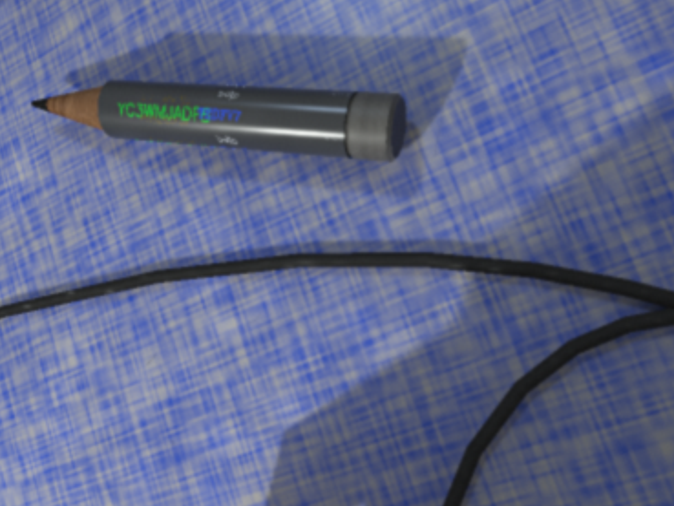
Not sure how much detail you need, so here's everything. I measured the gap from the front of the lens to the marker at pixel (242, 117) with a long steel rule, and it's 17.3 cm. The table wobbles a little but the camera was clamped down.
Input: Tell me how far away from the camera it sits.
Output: 17.3 cm
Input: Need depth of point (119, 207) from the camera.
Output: About 19.8 cm
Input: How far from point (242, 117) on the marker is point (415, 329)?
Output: About 6.9 cm
